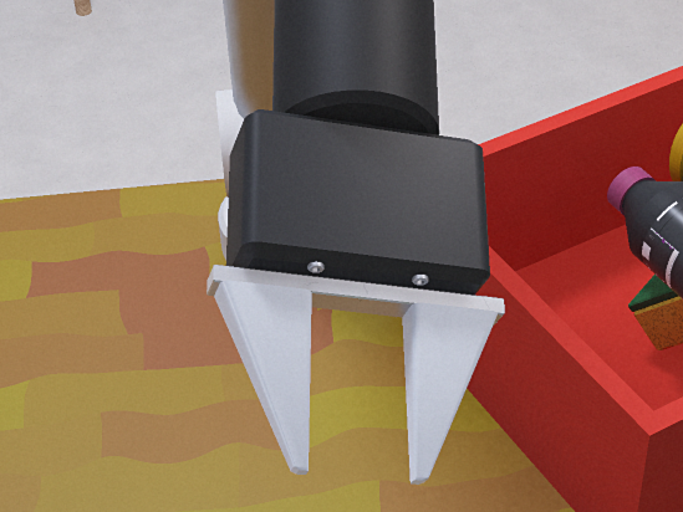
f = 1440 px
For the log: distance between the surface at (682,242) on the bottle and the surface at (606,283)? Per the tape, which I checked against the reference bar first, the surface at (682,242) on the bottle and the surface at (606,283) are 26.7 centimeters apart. 26.7 centimeters
